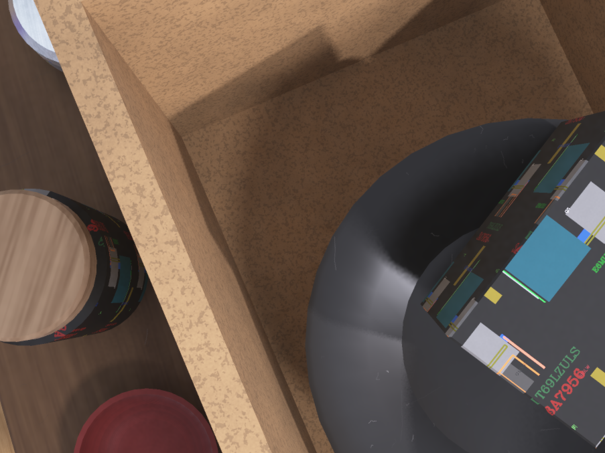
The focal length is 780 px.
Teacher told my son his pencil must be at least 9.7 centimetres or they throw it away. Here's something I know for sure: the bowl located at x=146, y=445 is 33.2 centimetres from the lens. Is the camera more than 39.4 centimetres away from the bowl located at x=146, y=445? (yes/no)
no
